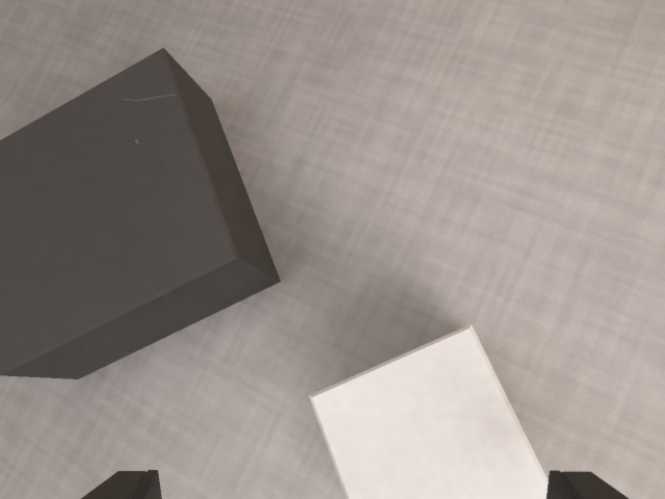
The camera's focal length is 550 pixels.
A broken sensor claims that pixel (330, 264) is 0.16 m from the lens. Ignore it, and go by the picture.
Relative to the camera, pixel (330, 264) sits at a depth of 0.166 m.
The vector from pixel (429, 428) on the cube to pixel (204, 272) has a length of 0.067 m.
